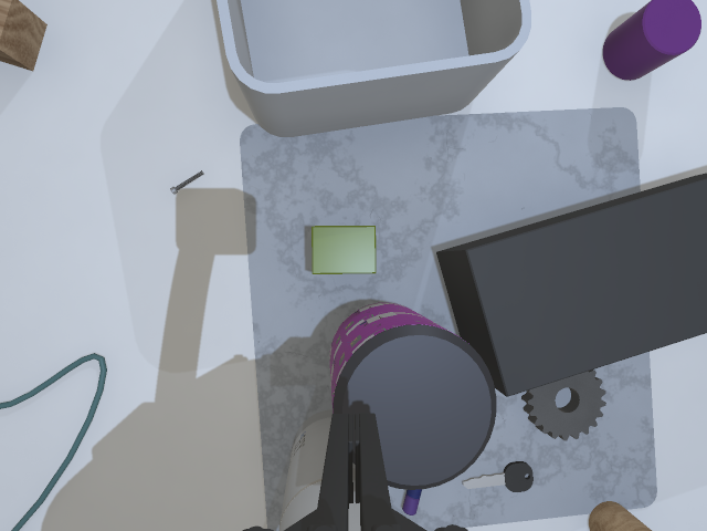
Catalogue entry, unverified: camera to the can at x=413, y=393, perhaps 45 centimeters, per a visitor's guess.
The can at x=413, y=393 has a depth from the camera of 19.3 centimeters.
